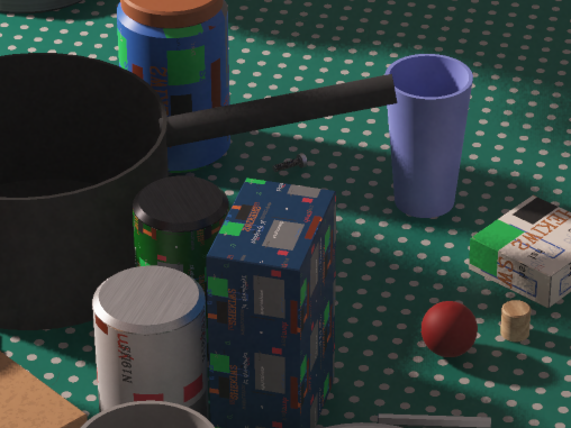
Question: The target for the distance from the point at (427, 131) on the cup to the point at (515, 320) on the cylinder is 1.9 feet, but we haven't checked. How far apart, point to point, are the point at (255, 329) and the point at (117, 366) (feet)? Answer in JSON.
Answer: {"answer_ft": 0.3}

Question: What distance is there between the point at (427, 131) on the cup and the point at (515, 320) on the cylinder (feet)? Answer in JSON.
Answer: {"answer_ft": 0.6}

